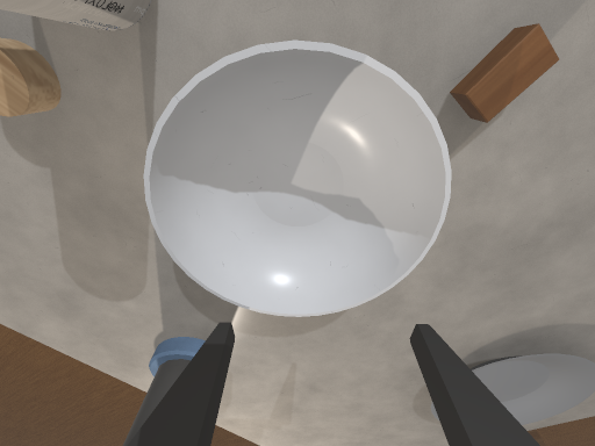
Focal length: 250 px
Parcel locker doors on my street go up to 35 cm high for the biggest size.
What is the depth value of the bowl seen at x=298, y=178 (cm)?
~18.8 cm

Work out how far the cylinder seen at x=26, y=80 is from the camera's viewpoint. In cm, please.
~13.9 cm

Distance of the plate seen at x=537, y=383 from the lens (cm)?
~34.9 cm

